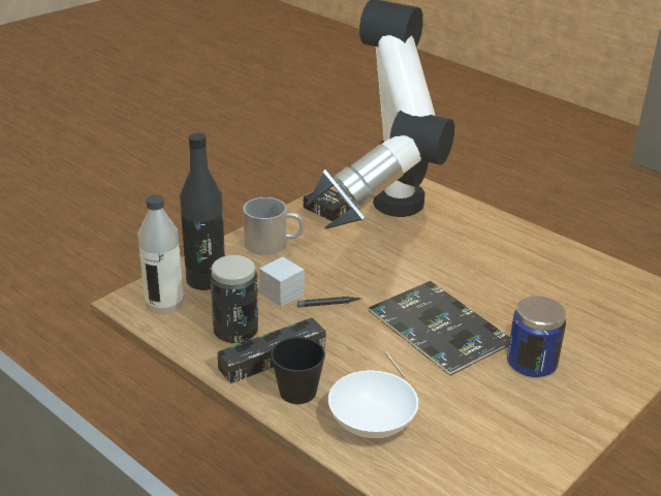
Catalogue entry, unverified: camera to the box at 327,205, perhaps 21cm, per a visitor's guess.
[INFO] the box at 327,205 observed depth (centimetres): 197
